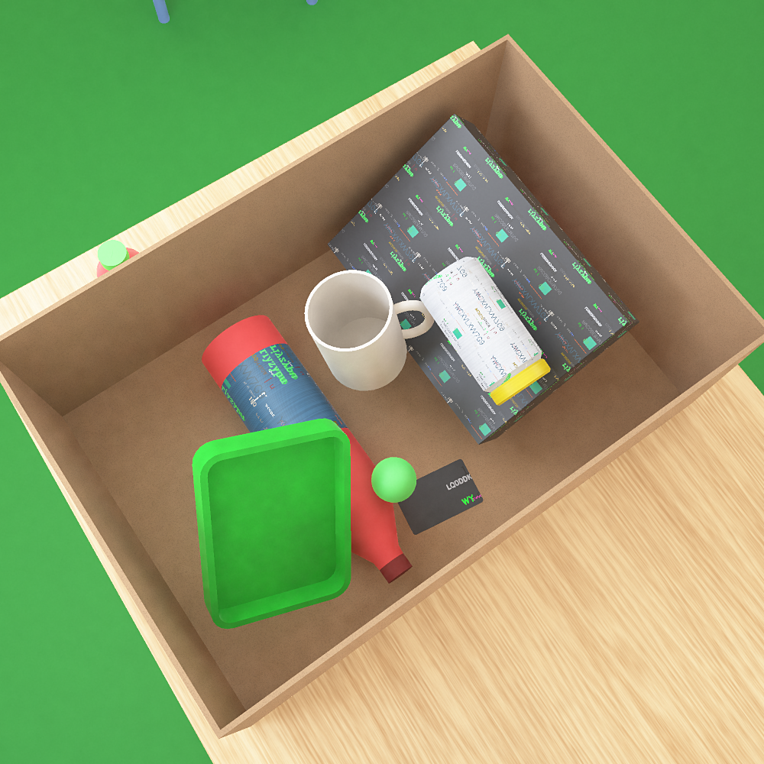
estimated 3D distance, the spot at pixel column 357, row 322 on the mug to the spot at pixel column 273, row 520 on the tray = 0.242 m.
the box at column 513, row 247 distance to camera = 0.919 m.
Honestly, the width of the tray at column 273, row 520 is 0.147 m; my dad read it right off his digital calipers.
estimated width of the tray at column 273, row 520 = 0.147 m.
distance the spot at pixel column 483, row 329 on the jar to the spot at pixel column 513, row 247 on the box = 0.122 m.
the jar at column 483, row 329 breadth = 0.065 m.
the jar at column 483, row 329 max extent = 0.133 m.
